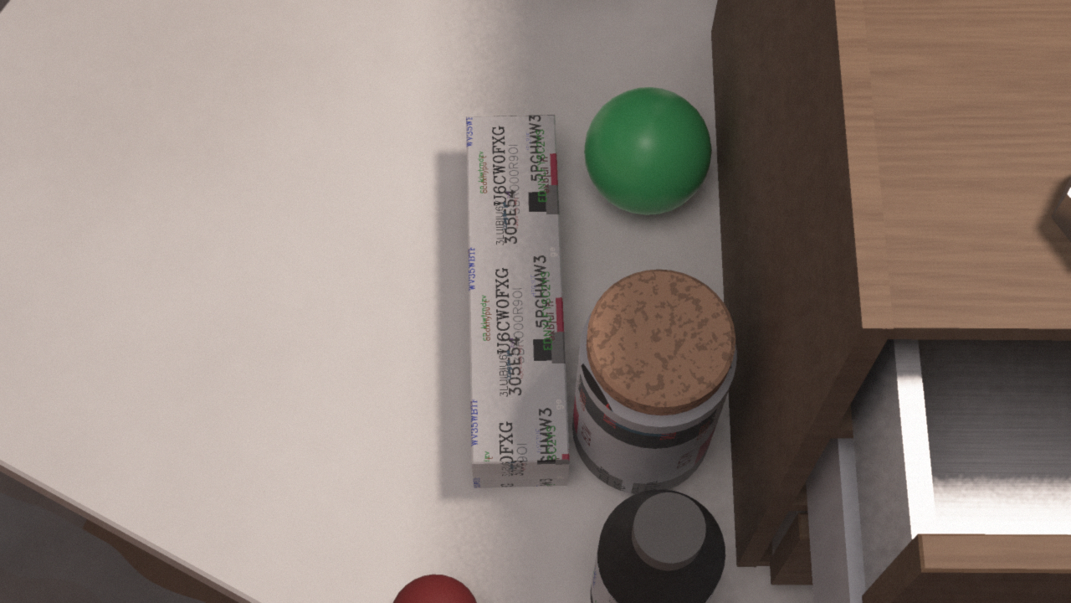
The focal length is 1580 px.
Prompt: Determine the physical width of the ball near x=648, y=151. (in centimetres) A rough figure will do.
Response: ~7 centimetres

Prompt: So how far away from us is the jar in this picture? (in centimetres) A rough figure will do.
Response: ~68 centimetres

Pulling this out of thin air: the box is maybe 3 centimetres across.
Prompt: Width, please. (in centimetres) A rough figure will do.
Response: ~5 centimetres

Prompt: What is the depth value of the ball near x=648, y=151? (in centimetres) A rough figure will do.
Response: ~80 centimetres

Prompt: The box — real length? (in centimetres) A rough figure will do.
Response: ~19 centimetres

